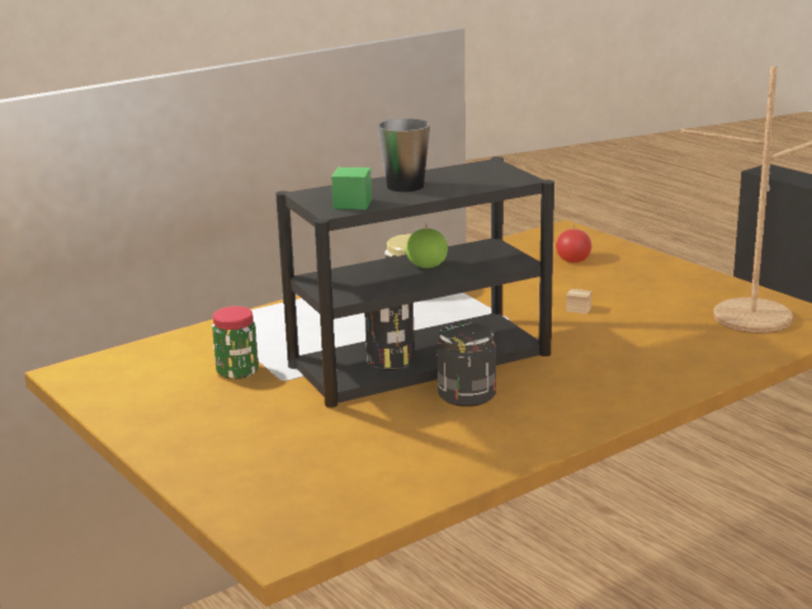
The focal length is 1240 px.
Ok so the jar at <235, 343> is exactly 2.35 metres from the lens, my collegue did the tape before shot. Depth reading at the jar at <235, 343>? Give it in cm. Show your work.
Depth = 235.0 cm (from the question)
Answer: 235.0 cm
